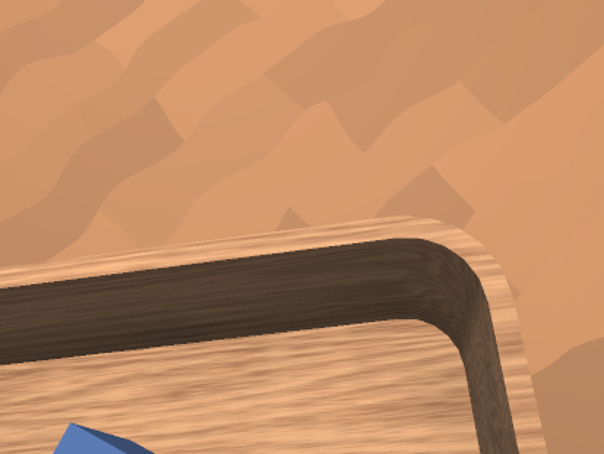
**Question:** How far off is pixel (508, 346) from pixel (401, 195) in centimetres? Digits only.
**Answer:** 10

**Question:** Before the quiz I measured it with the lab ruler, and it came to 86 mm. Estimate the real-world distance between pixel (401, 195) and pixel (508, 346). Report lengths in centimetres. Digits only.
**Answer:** 8.6

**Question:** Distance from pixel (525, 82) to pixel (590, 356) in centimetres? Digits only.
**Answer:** 8.2

